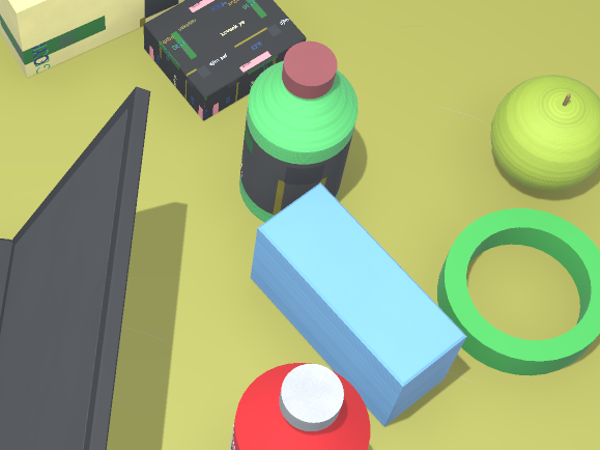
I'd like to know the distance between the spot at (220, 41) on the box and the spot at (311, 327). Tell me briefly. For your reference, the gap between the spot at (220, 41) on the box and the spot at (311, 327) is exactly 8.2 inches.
It's 8.2 inches.
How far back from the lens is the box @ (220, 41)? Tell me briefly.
35.1 inches from the camera.
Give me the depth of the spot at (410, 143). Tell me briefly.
35.6 inches from the camera.
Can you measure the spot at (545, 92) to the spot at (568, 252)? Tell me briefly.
It comes to 3.9 inches.
